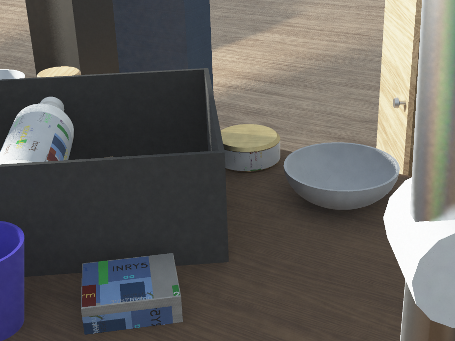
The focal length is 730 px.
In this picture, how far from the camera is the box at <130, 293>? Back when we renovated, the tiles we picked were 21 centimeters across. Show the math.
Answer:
Actual size ≈ 8.4 cm
Opposite edges: (81, 299), (178, 286)
Size in the image = √((178 − 81)² + (299 − 286)²) = 98 px
Distance from the camera = focal length × actual size / size in the image = 730 × 8.4 / 98 = 62.6 cm
